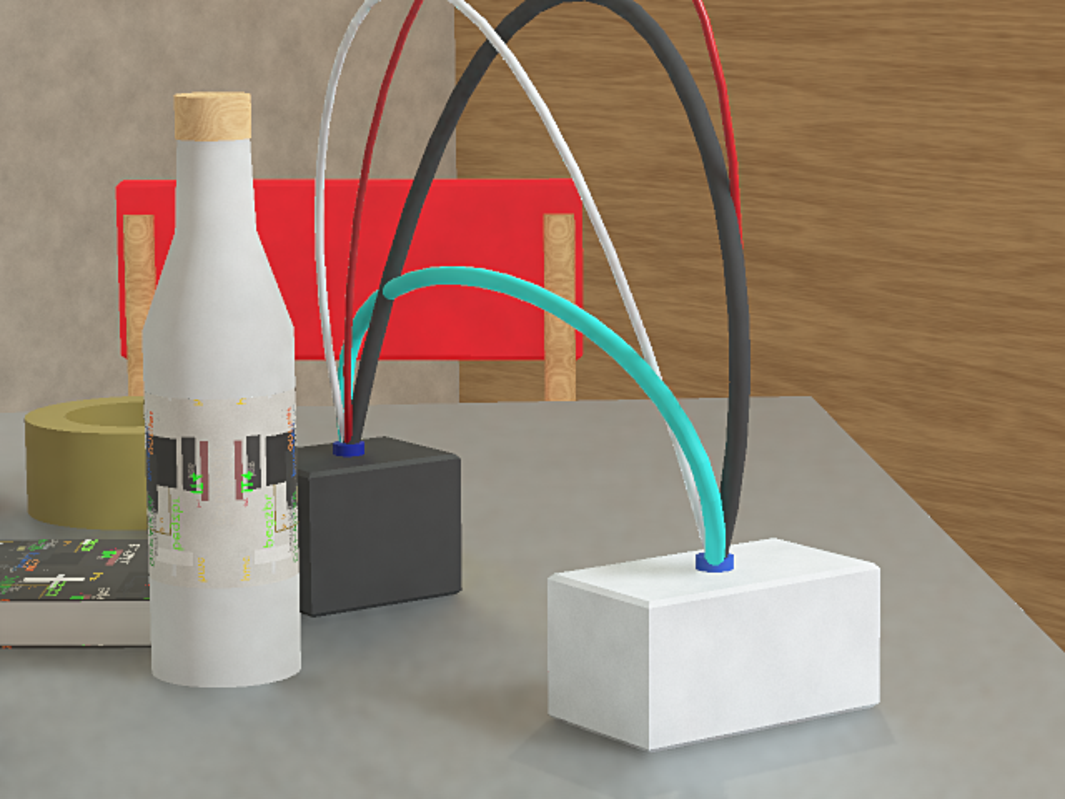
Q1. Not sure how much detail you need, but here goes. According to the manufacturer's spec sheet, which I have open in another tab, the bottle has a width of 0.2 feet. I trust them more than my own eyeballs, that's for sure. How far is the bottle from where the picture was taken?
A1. 4.2 feet

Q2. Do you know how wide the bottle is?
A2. 0.2 feet

